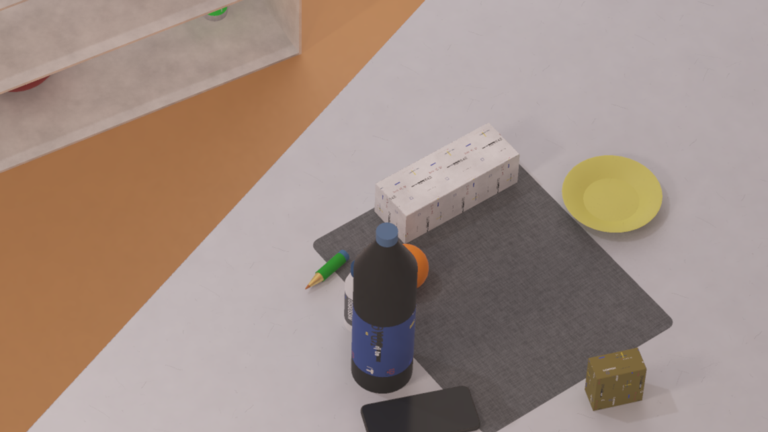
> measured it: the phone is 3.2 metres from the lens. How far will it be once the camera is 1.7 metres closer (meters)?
1.5
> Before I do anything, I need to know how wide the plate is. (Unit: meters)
0.1
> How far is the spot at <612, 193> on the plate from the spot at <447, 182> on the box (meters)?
0.2
